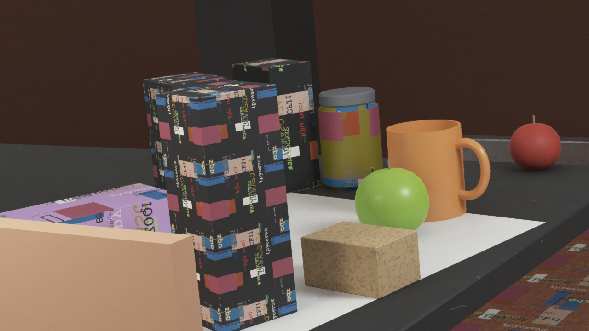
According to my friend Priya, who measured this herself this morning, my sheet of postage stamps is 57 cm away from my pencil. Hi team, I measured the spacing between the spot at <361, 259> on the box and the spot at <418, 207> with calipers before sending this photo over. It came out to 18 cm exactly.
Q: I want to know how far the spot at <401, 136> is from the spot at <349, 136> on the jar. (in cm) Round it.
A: Straight line: 18 cm.
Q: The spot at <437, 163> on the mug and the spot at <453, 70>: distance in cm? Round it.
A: 305 cm
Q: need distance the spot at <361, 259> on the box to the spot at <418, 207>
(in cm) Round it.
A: From what you told me, 18 cm.
